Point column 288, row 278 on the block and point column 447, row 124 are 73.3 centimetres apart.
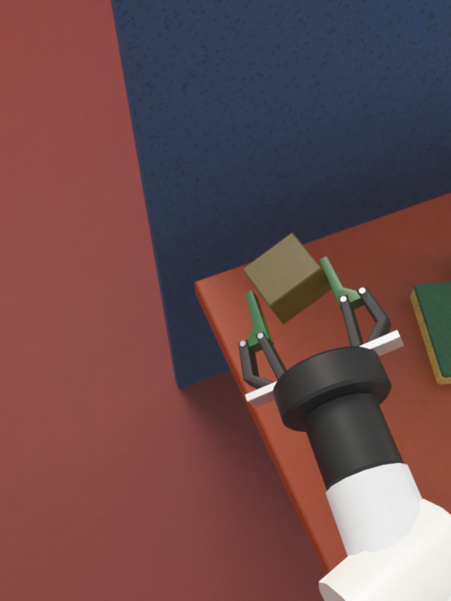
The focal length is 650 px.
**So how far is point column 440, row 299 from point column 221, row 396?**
I get 90.2 centimetres.

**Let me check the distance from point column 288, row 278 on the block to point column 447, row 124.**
According to the information above, 73.3 centimetres.

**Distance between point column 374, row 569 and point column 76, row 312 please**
Straight line: 147.9 centimetres.

